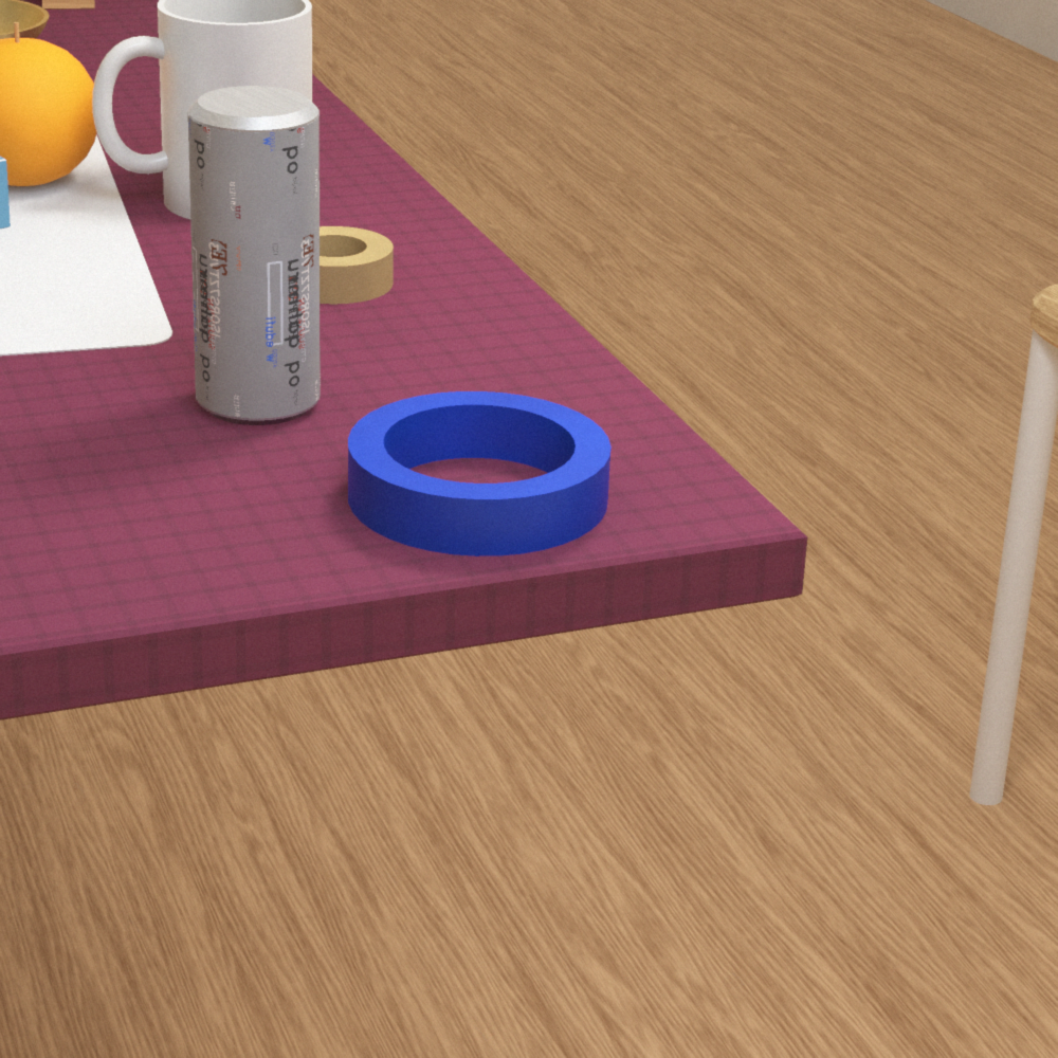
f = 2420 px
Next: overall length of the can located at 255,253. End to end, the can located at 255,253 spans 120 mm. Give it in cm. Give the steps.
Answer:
Physical size = 12.0 cm (as stated)
No estimate is needed, so the answer is 12.0 cm.
